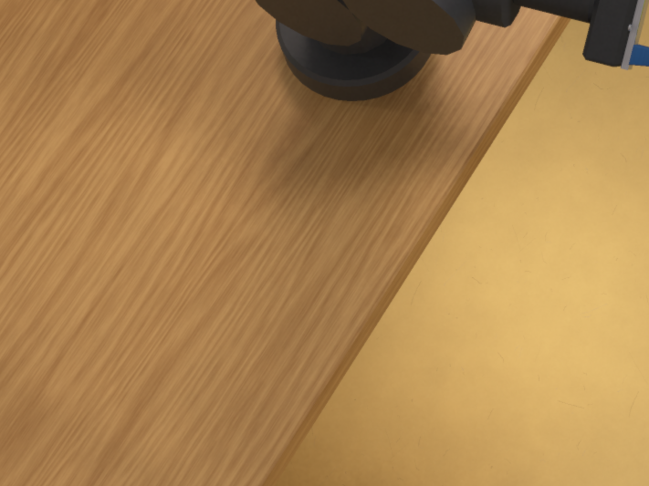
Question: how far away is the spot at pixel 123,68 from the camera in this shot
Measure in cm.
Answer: 197 cm

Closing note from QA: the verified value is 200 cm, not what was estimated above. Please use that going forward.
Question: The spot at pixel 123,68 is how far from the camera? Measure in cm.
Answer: 200 cm

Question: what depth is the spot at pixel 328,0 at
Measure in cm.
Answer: 180 cm

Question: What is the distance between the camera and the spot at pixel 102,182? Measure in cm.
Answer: 196 cm

